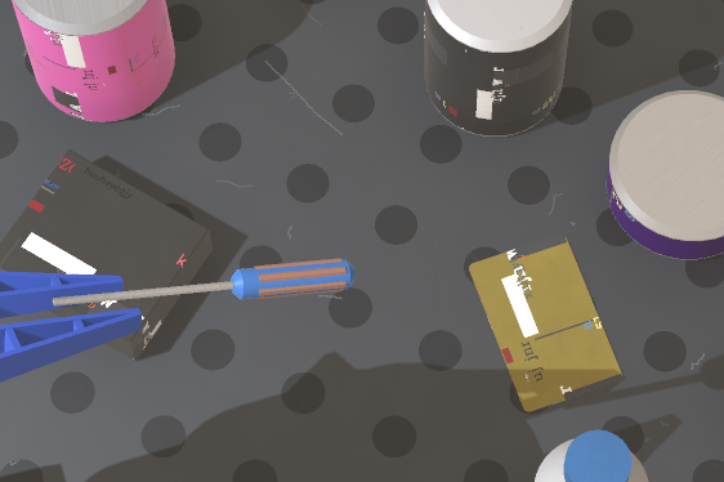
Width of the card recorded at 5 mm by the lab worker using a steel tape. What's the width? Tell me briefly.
Roughly 5 centimetres. The 5 mm figure must have the wrong number or unit.
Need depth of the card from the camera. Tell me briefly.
136 centimetres or so.
